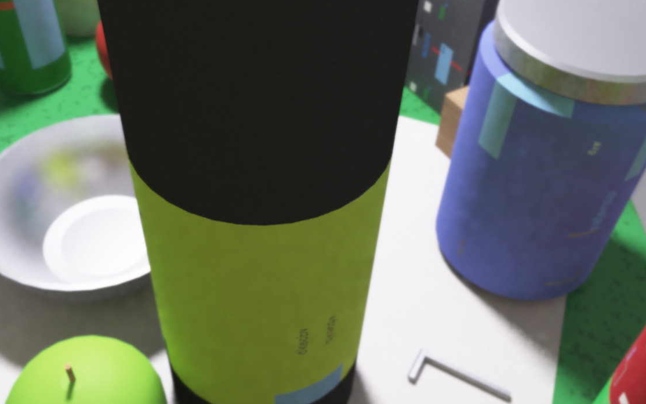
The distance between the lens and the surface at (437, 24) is 0.449 meters.
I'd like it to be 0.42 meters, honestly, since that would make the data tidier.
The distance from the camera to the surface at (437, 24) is 0.449 meters.
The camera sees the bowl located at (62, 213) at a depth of 0.397 meters.
